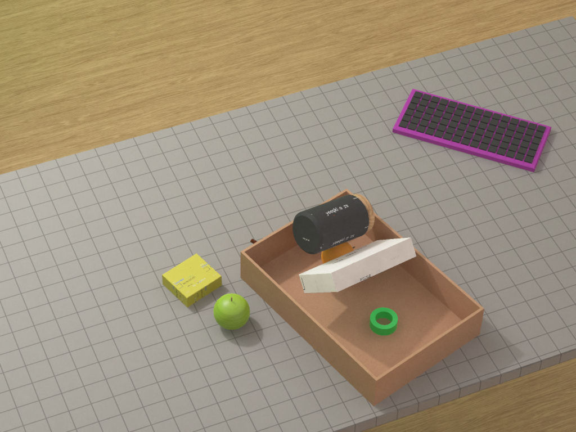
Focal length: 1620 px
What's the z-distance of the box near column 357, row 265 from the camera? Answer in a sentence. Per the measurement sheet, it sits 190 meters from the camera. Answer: It looks closer to 2.91 meters, so I'd double-check that 190 meters.
